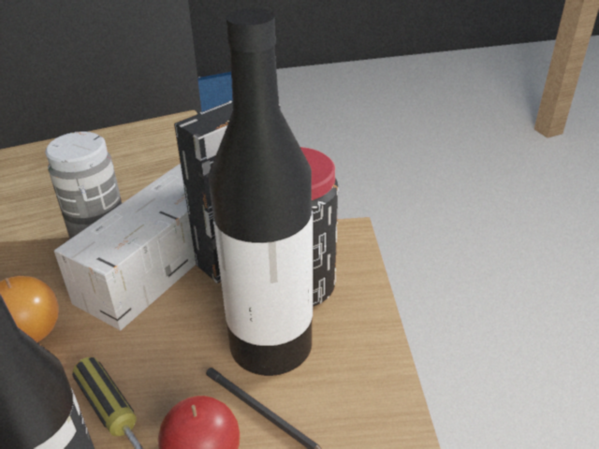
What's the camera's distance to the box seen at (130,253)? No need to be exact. About 56 cm.
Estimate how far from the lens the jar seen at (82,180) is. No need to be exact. About 59 cm.
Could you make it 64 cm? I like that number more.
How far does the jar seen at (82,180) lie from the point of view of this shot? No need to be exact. About 59 cm.
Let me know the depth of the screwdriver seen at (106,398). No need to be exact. About 49 cm.
